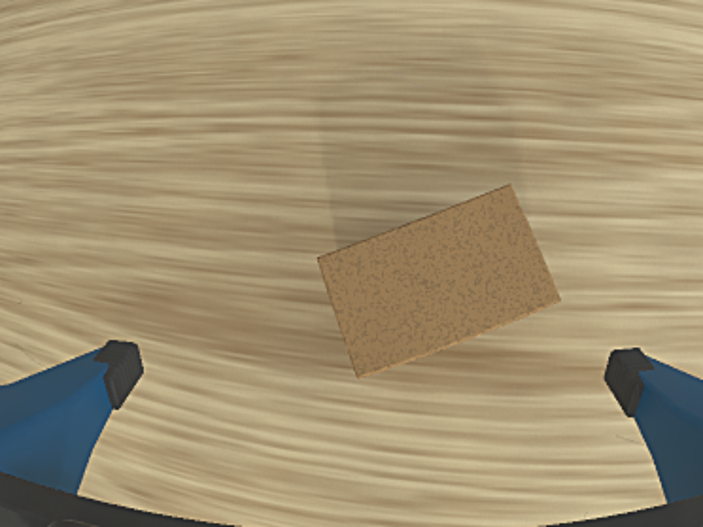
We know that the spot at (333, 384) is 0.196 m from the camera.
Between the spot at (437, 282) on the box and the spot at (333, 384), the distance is 0.067 m.
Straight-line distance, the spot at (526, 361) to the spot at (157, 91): 0.214 m.
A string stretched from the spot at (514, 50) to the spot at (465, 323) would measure 0.131 m.
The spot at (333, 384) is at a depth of 0.196 m.
